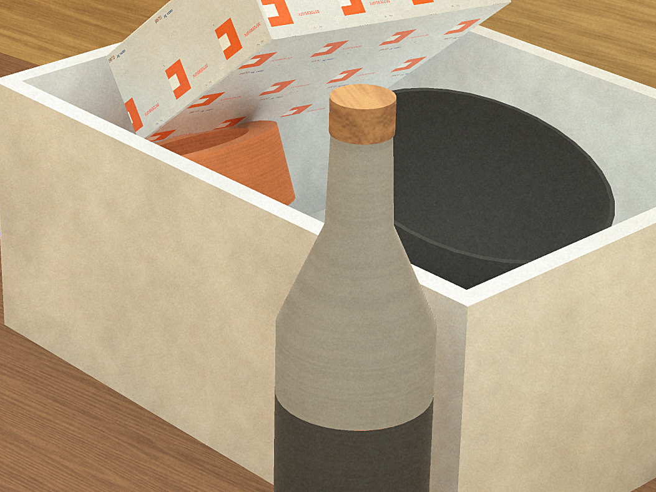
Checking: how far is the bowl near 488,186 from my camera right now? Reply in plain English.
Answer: About 50.4 inches.
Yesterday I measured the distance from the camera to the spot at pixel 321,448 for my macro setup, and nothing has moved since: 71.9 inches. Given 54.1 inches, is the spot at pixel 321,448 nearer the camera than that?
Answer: no
